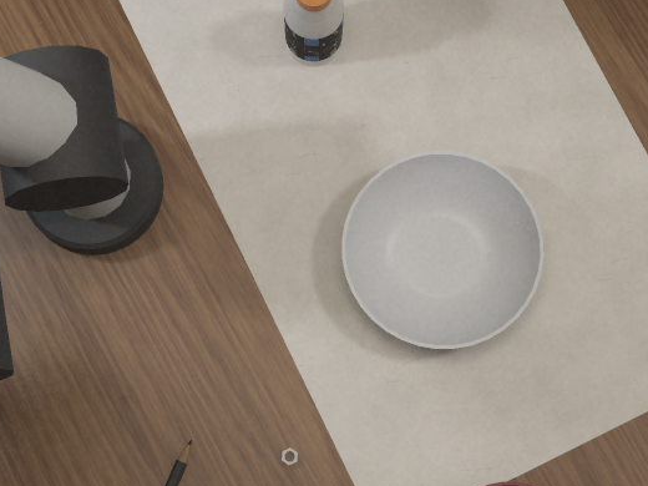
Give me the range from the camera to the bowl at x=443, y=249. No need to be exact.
1.21 m
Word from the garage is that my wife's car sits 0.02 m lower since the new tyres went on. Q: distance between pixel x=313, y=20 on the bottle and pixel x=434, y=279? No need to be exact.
0.24 m
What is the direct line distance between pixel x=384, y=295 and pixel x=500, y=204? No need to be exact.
0.13 m
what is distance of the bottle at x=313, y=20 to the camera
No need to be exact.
1.15 m
